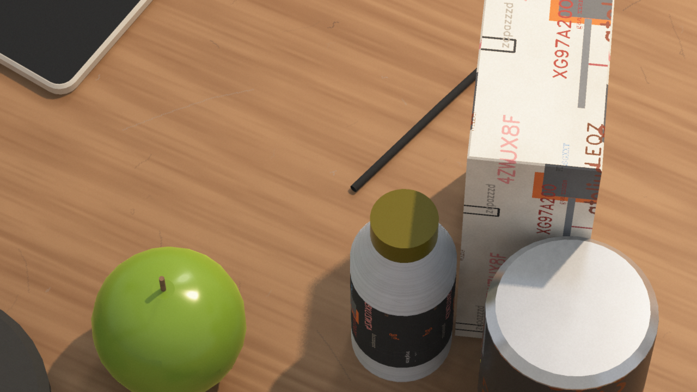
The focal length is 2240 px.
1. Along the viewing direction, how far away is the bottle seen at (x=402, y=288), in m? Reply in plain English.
The range from the camera to the bottle seen at (x=402, y=288) is 0.988 m.
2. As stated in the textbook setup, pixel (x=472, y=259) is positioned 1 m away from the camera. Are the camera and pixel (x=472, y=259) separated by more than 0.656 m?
Yes
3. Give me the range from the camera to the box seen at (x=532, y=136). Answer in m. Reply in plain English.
Along the camera's viewing axis, the box seen at (x=532, y=136) is 0.933 m out.
